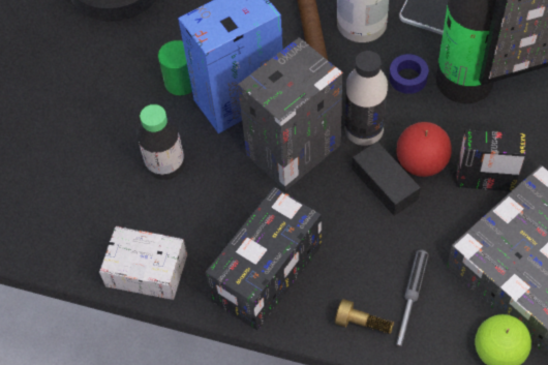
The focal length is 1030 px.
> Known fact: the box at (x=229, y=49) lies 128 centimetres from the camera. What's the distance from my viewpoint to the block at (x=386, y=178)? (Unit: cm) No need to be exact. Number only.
133
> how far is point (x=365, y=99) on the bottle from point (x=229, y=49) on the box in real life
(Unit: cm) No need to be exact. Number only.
18
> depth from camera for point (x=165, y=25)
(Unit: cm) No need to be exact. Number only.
151
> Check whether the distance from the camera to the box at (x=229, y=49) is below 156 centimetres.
Yes.
